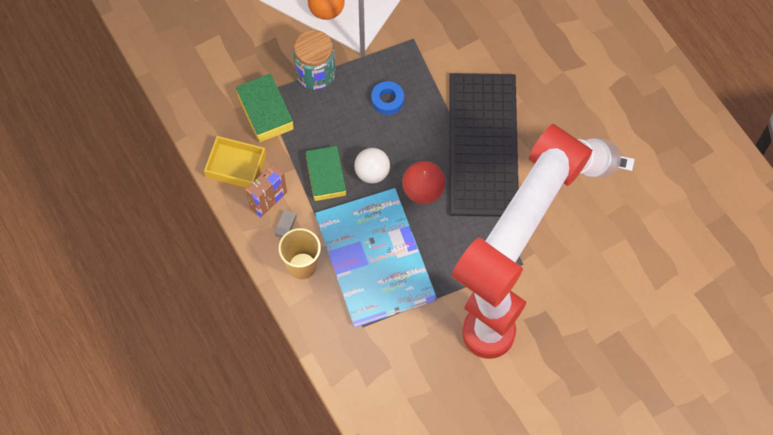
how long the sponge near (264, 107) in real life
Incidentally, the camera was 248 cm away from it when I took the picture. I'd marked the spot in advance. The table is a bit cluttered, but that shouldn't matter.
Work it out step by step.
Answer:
Distance from the camera: about 248.0 cm (given)
Endpoints: (252, 80), (277, 135)
Apparent size = sqrt((277 - 252)^2 + (135 - 80)^2) = 60 px
Focal length: about 1290 px
Physical size = distance from the camera * apparent size / focal length = 248.0 * 60 / 1290 = 11.5 cm
